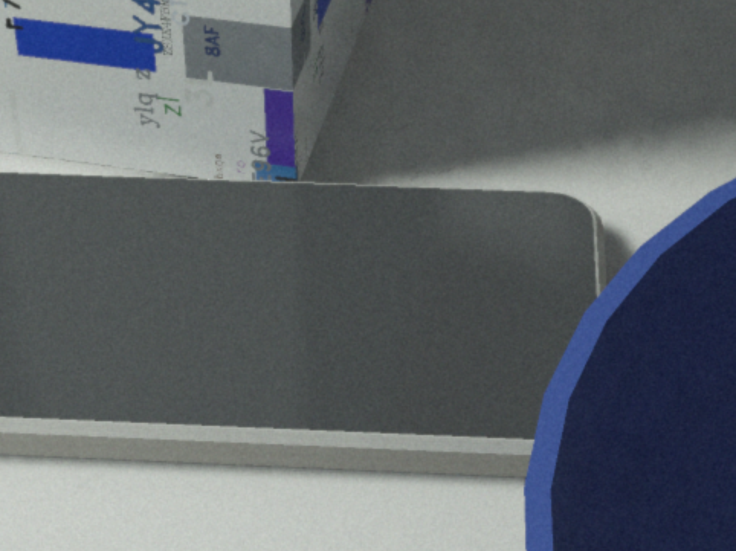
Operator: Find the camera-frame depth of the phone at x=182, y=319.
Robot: 33cm.
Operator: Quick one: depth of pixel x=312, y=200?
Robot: 35.5cm.
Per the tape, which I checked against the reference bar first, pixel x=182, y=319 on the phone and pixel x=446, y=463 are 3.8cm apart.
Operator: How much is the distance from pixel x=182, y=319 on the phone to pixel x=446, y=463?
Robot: 3.8cm.
